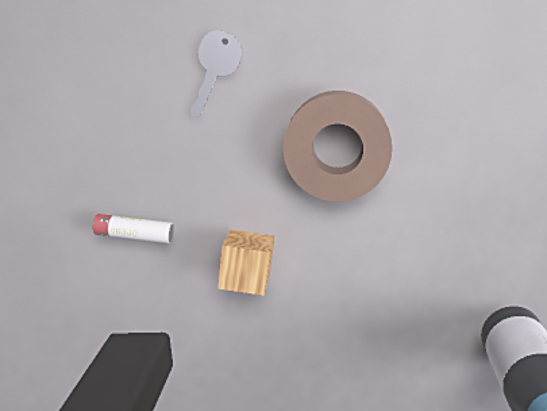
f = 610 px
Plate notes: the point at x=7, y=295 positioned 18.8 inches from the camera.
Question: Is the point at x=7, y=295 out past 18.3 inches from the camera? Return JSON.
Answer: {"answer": true}

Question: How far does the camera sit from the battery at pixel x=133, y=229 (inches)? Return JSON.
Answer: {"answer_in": 17.1}

